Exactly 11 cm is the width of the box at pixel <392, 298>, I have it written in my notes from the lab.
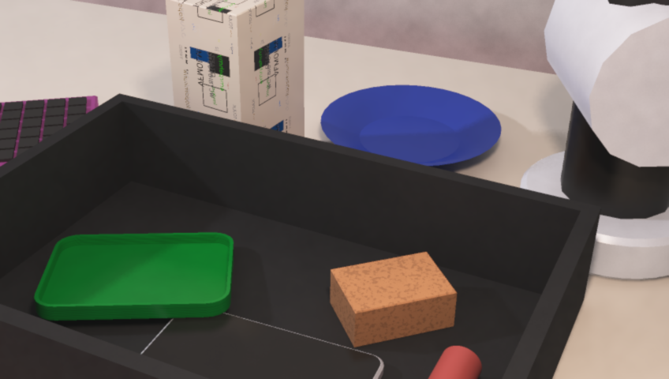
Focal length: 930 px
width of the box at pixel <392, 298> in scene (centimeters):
11
